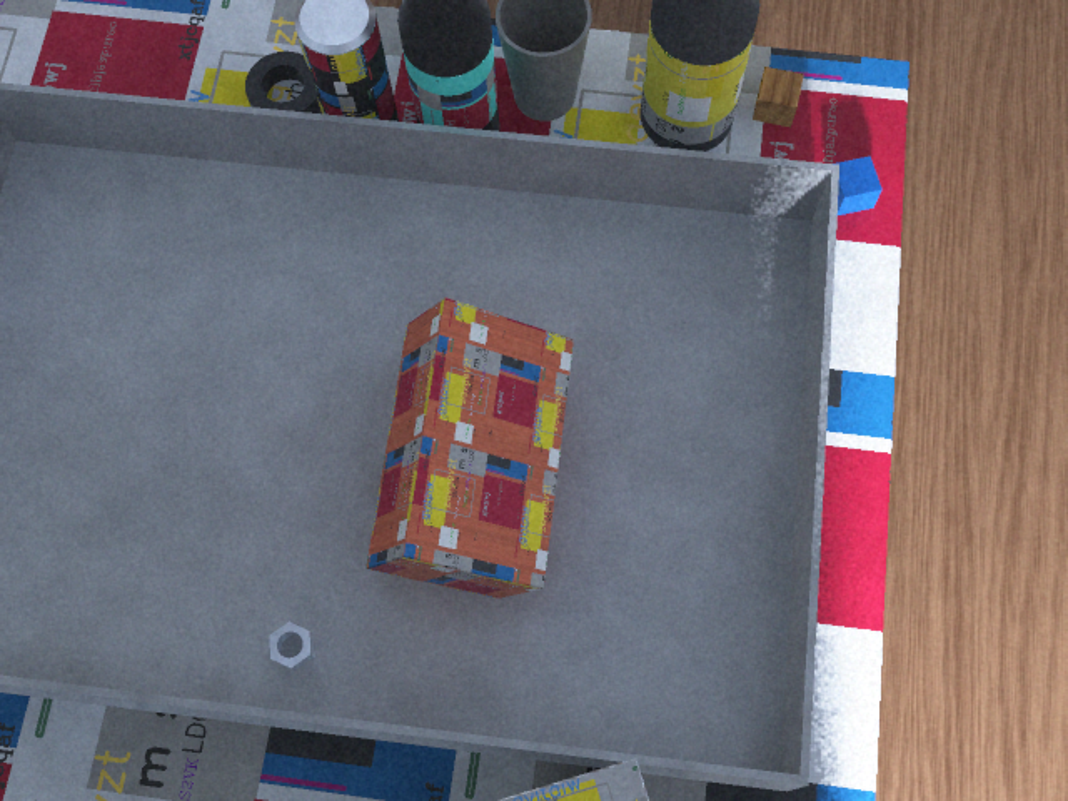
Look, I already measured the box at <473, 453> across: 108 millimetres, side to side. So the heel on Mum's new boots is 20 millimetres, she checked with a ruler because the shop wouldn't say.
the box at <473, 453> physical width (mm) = 108
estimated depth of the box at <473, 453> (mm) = 790
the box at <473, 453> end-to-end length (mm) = 175
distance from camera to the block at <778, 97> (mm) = 933
